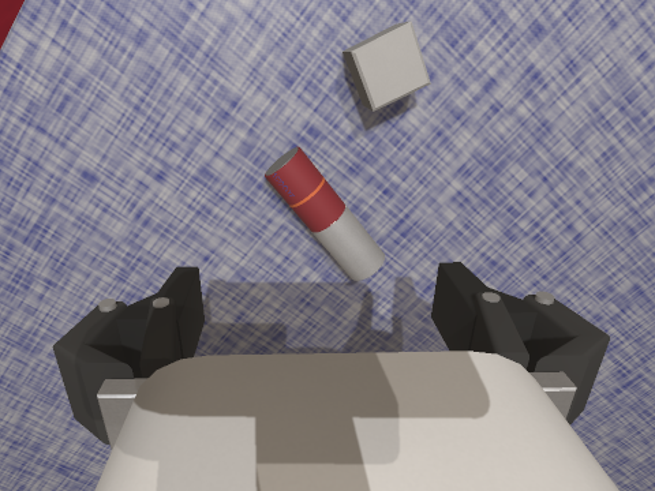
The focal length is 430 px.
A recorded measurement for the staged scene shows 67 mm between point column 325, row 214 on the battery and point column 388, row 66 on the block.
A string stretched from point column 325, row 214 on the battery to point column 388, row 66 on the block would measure 67 mm.
